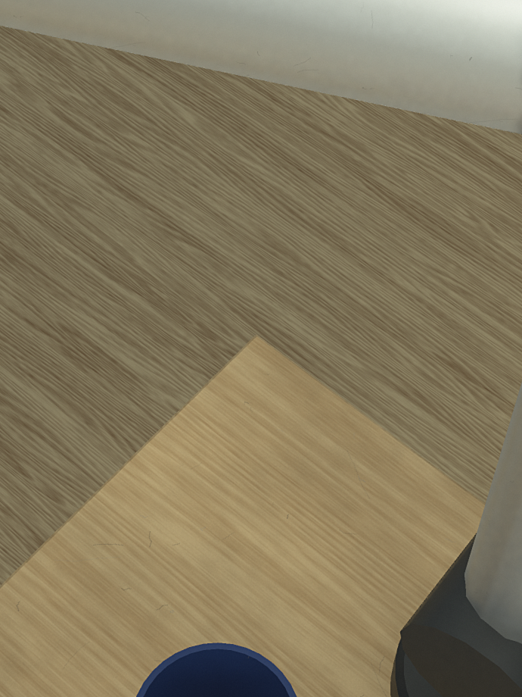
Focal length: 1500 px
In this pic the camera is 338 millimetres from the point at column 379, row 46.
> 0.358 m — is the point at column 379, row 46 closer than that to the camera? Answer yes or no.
Yes.
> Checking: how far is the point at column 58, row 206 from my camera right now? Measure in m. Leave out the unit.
1.843
